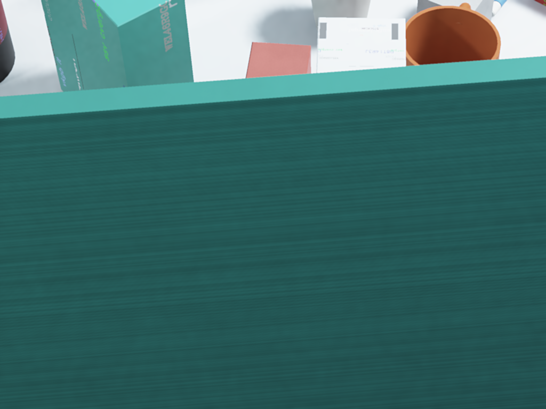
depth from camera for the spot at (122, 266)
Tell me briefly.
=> Close to 1.047 m.
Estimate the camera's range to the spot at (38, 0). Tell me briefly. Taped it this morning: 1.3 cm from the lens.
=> 1.3 cm can't be right. It looks like about 1.312 m.
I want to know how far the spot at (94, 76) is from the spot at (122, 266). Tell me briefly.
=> approx 0.177 m
